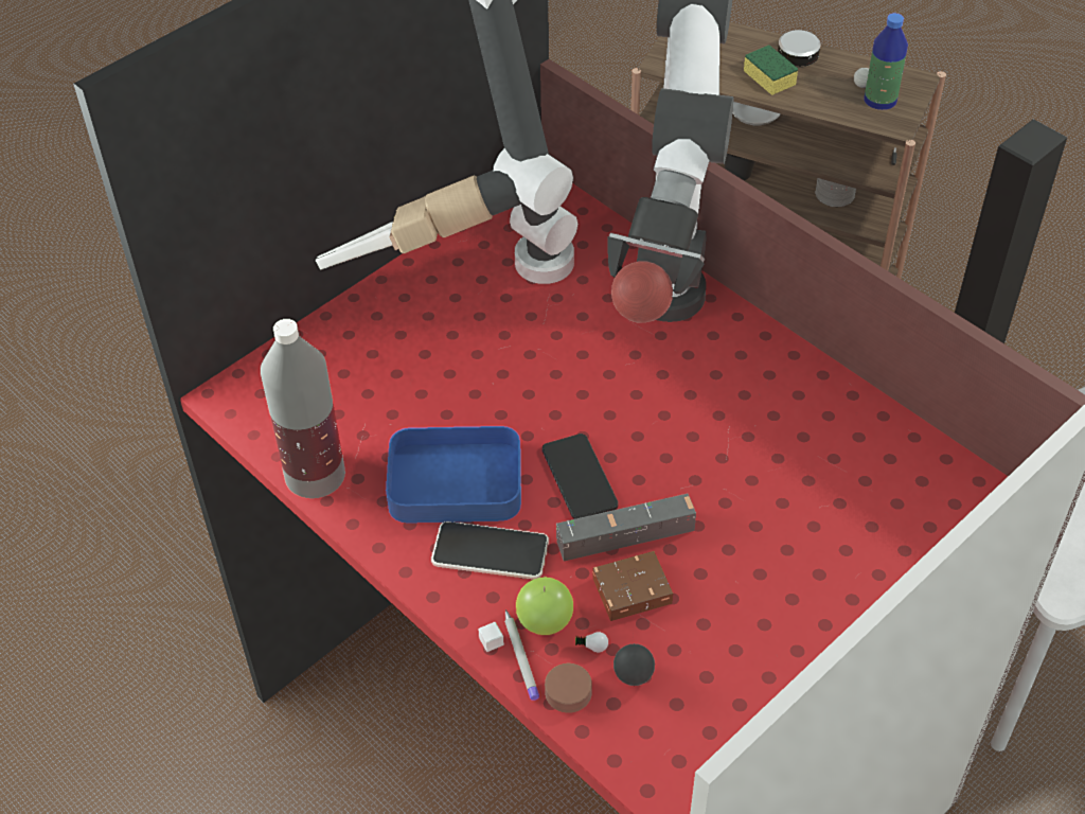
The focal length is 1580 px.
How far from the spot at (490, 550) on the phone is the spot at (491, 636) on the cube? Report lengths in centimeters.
15 cm
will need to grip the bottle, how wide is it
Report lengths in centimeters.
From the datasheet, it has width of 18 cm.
18 cm
